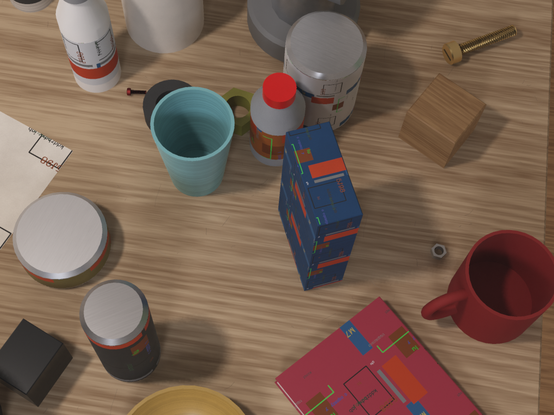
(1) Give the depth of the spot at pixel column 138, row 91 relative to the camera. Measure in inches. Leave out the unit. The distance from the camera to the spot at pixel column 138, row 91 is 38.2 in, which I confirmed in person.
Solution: 38.2
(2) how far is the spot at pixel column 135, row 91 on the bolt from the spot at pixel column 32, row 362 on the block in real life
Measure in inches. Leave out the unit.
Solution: 12.1
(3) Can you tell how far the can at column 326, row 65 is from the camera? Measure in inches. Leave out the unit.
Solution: 34.1
